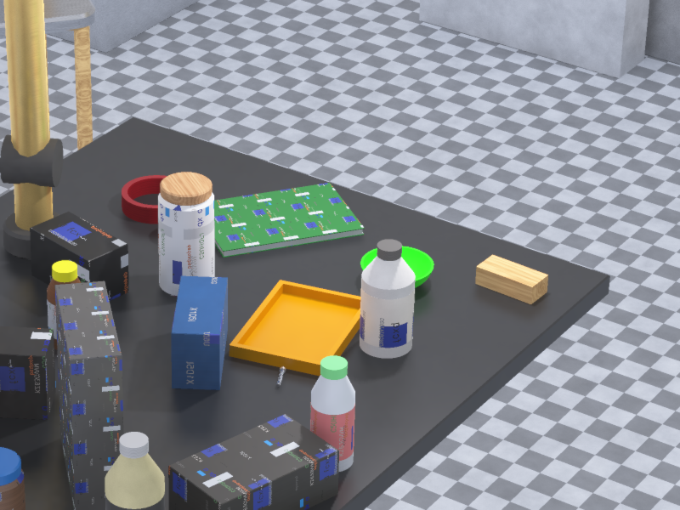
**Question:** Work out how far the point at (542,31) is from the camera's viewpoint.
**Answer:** 5.4 m

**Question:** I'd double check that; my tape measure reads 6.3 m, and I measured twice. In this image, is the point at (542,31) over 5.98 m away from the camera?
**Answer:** Yes

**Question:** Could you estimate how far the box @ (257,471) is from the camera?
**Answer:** 3.2 m

